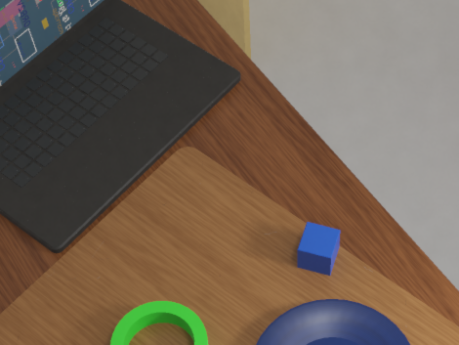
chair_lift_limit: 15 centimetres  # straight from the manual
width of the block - 4 centimetres
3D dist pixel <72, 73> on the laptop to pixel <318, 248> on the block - 42 centimetres
